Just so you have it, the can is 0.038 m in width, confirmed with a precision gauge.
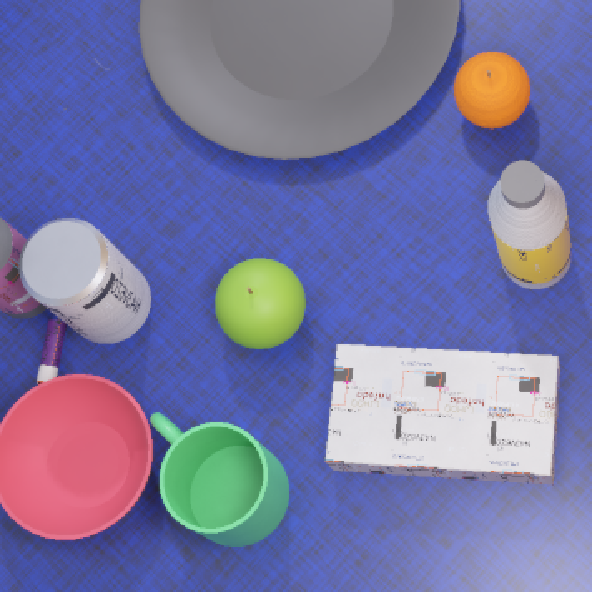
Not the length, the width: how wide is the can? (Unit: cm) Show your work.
Actual size ≈ 3.8 cm (as stated)
Answer: 3.8 cm
